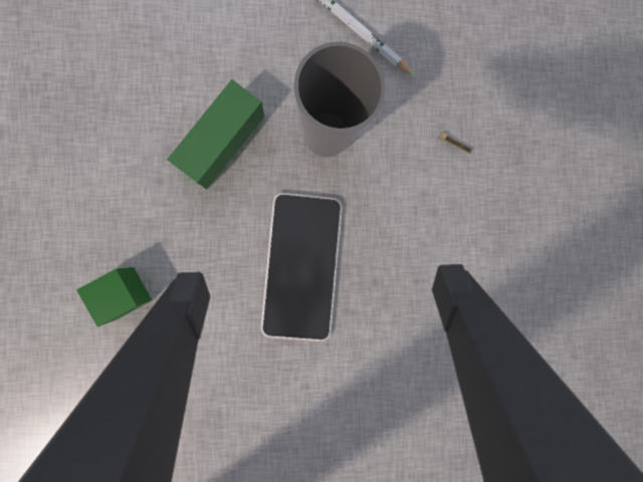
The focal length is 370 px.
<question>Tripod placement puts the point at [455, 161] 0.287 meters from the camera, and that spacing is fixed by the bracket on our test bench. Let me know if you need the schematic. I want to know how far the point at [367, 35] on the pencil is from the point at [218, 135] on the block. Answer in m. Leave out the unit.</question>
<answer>0.135</answer>
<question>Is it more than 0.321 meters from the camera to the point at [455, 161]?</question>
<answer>No.</answer>
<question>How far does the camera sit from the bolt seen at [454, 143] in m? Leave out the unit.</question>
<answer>0.283</answer>
